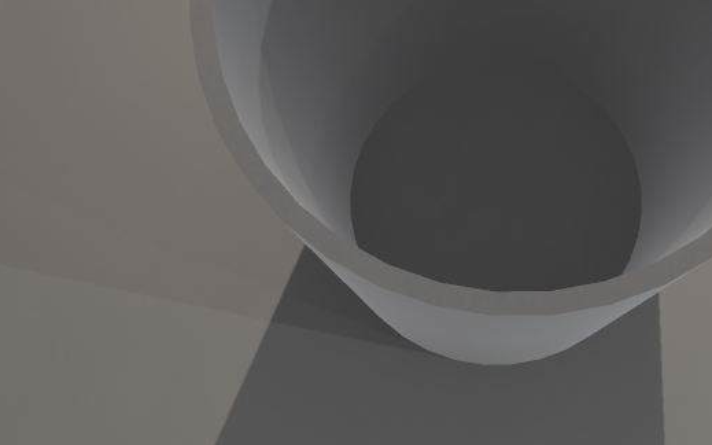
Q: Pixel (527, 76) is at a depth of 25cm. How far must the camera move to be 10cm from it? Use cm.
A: 15
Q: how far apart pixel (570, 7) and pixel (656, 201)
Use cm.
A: 3
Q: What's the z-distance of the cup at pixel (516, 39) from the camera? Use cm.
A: 24
